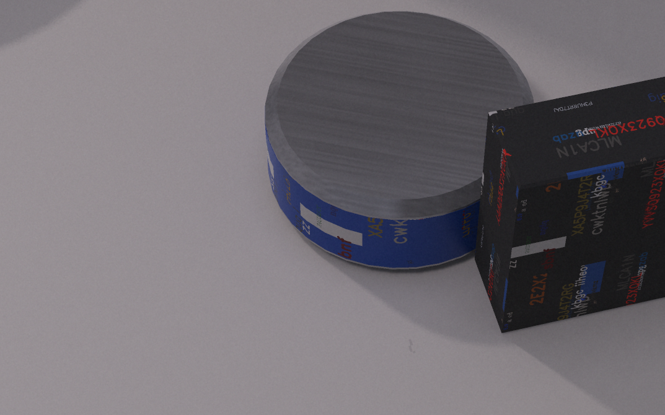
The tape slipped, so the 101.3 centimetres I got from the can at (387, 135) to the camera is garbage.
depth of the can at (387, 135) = 53.3 centimetres
